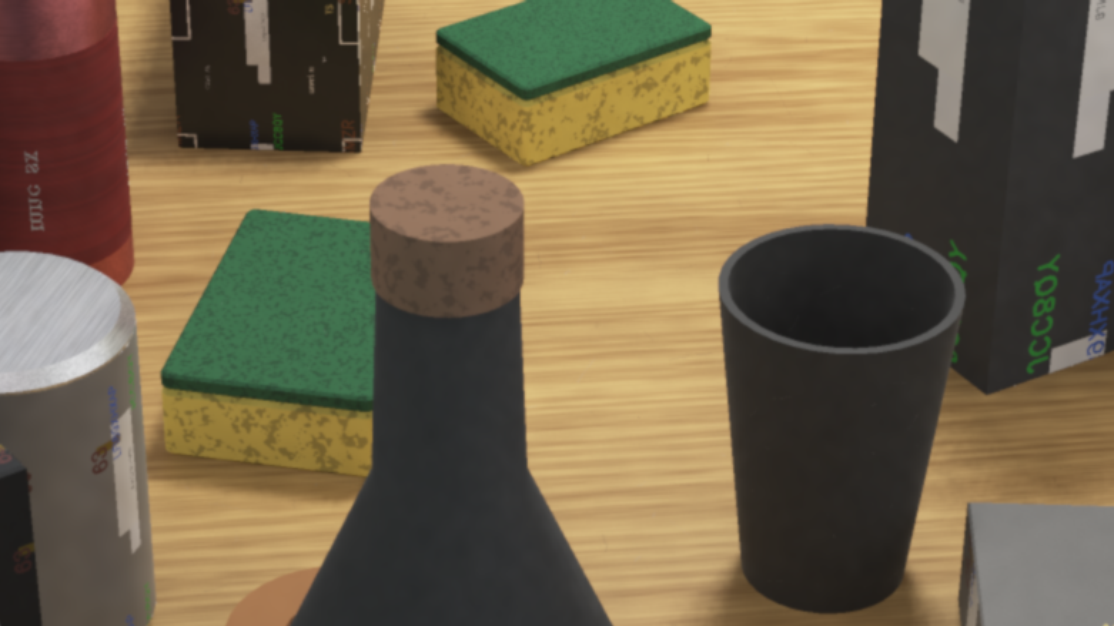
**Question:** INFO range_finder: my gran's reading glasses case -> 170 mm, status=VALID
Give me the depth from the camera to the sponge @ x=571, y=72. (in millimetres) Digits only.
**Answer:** 1270

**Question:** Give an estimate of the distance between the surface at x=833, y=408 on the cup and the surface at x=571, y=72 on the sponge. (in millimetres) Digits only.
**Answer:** 311

